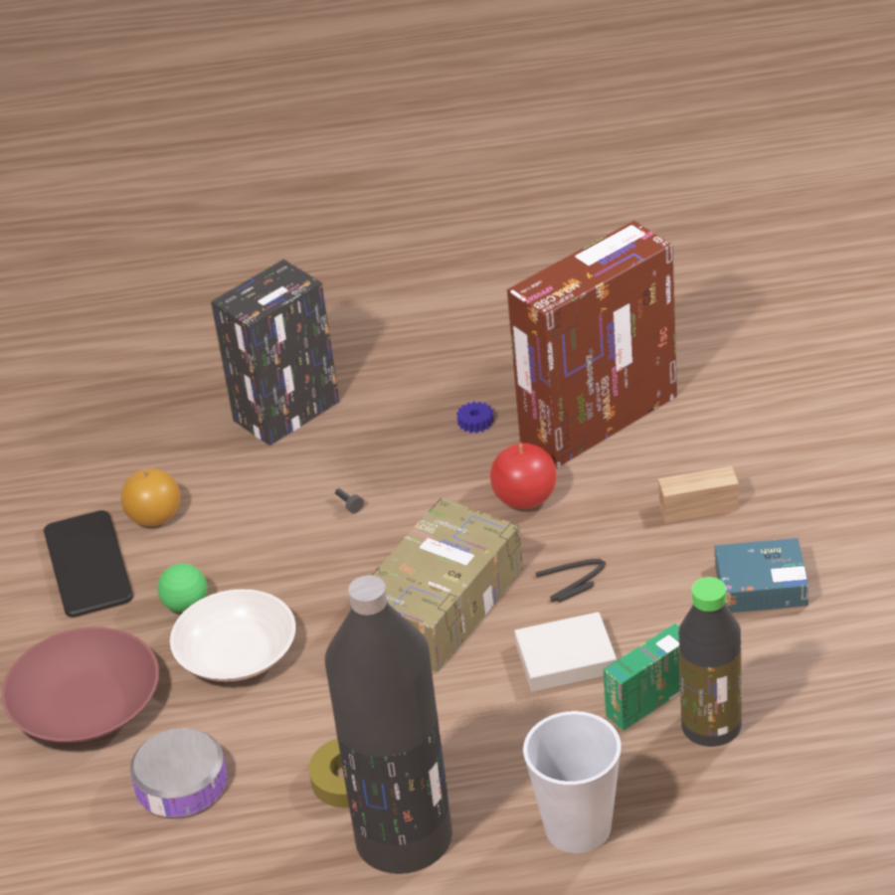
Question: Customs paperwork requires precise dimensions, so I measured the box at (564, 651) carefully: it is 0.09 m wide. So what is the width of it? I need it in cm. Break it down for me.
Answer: Real span = 9.0 cm, as given
Answer: 9.0 cm
